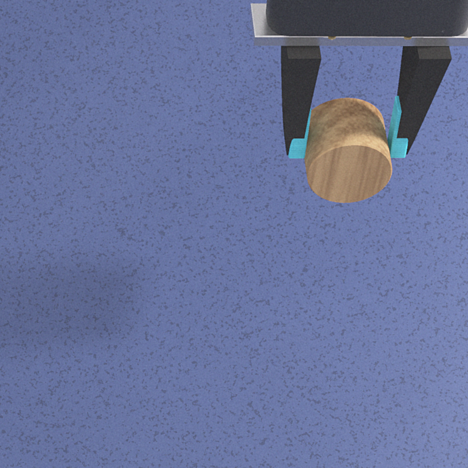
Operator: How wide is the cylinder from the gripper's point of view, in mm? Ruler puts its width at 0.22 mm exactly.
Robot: It looks closer to 39 mm, so I'd double-check that 0.22 mm.
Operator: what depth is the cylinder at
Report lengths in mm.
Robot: About 917 mm.
